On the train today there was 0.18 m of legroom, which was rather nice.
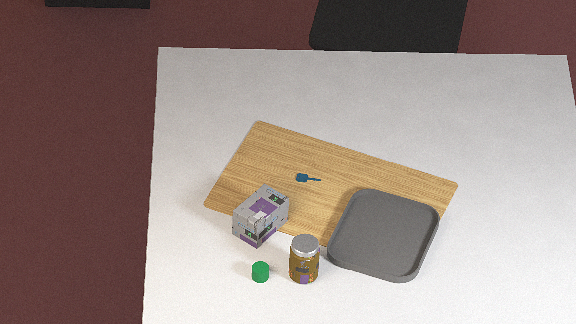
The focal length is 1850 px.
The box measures 0.1 m across.
